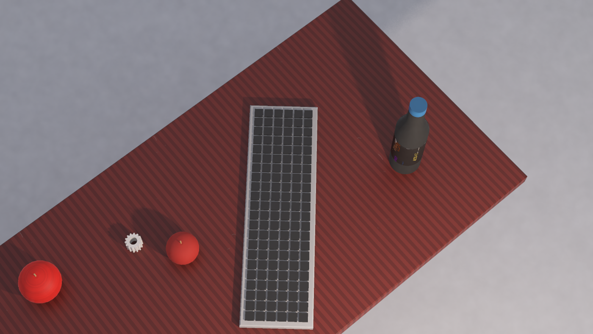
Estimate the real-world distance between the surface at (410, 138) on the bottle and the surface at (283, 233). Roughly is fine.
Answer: 0.3 m
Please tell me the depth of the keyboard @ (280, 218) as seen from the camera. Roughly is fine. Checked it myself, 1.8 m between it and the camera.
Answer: 1.8 m
